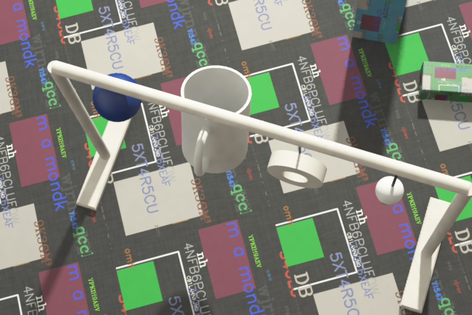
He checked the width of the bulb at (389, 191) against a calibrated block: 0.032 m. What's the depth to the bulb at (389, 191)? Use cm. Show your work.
True span ~ 3.2 cm (your figure)
Endpoints: (376, 194), (402, 186)
Span in the image = sqrt((402 - 376)**2 + (194 - 186)**2) = 27 px
Focal length ~ 940 px
Depth = focal length * true span / span in the image = 940 * 3.2 / 27 = 111.4 cm
